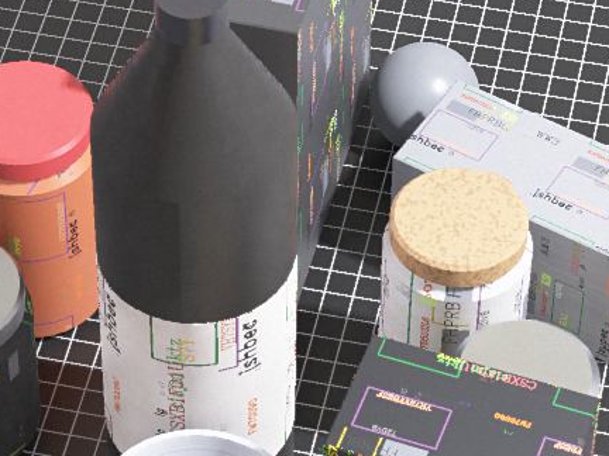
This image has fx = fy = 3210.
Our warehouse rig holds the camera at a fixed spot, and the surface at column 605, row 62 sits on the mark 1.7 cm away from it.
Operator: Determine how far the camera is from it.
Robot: That 1.7 cm doesn't fit this picture. I'd estimate 1.7 m.
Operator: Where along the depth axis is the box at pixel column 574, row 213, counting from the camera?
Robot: 1.53 m
